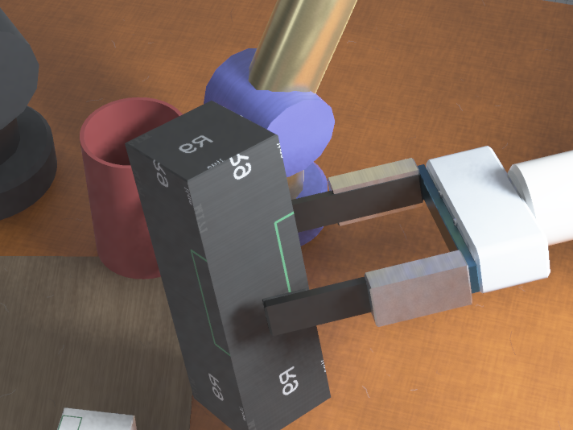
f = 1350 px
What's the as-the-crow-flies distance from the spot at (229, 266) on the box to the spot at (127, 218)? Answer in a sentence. The segment joining the spot at (229, 266) on the box and the spot at (127, 218) has a length of 21.1cm.
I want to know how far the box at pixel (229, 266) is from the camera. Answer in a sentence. The camera is separated from the box at pixel (229, 266) by 77.9cm.
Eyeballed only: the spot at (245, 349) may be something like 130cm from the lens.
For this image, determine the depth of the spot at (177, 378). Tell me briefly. The spot at (177, 378) is at a depth of 94.8cm.
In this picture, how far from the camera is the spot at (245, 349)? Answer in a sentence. The range from the camera to the spot at (245, 349) is 81cm.
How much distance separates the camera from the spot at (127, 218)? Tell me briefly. The spot at (127, 218) is at a depth of 97.1cm.
